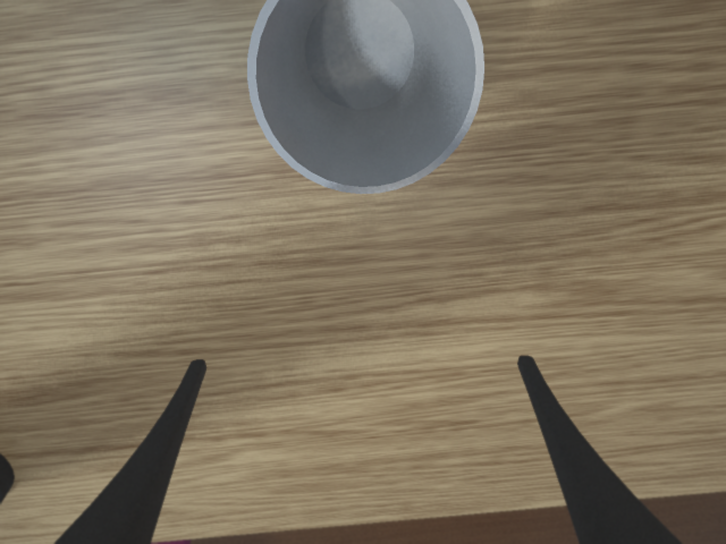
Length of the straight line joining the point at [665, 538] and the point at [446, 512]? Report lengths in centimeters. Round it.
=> ~39 centimetres
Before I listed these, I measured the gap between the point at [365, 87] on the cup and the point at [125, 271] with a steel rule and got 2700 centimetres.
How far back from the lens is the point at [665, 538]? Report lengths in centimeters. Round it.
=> ~9 centimetres
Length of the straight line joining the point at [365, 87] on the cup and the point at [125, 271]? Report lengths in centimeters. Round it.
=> 2700 centimetres can't be right. It looks like about 18 centimetres.
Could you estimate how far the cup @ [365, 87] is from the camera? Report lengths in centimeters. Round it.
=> ~24 centimetres
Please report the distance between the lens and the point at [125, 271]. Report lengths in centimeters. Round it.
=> ~30 centimetres
